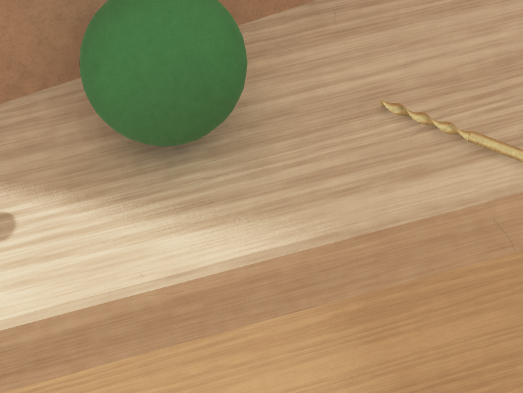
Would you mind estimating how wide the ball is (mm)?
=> 49
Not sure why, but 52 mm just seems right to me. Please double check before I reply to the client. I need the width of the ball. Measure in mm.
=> 49
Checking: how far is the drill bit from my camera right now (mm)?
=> 486
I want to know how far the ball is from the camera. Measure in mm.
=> 457
